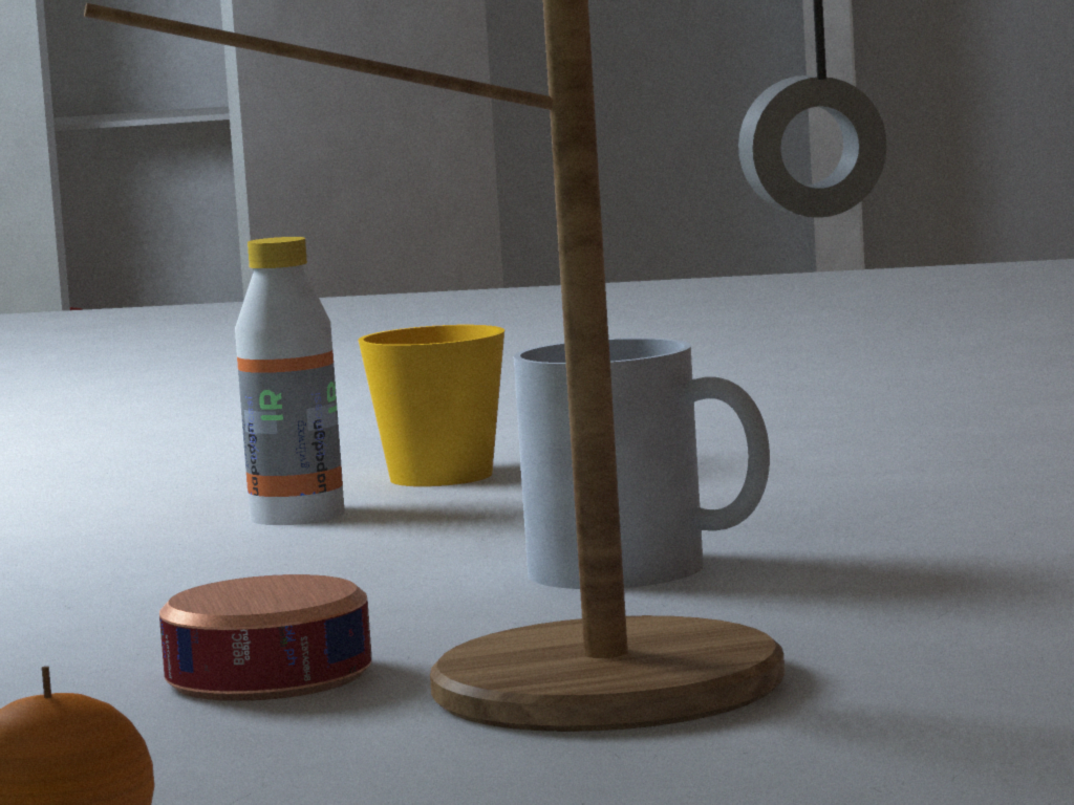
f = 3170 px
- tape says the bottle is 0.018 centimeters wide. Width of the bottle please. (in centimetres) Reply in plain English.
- I think there's been a mix-up: it looks like 5 centimeters, not 0.018 centimeters.
